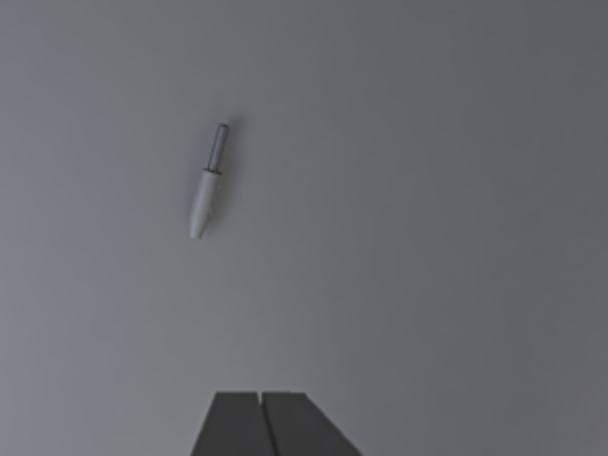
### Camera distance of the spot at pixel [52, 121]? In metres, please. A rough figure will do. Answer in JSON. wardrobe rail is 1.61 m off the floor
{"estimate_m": 0.28}

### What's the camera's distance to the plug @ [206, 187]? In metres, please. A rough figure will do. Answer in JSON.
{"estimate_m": 0.28}

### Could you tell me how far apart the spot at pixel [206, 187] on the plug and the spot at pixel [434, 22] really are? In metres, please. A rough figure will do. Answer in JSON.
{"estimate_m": 0.1}

